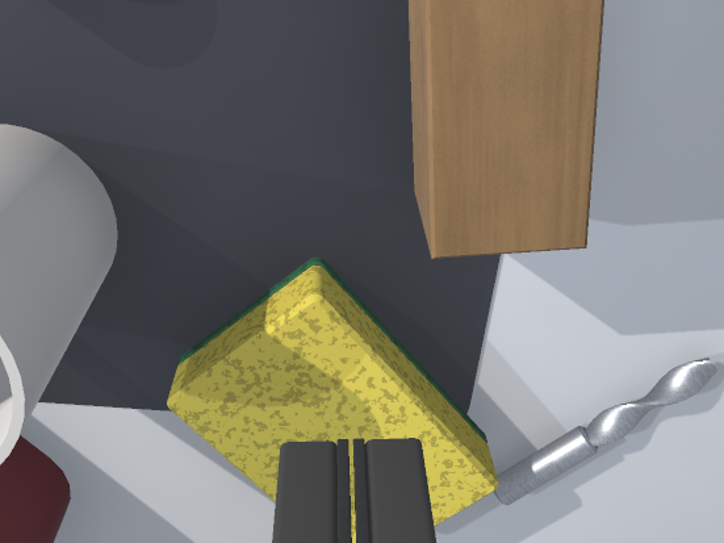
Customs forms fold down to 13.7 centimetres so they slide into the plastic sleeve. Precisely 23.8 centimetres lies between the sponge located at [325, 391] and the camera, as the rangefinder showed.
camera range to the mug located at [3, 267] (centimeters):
17.2
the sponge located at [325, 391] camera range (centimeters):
23.8
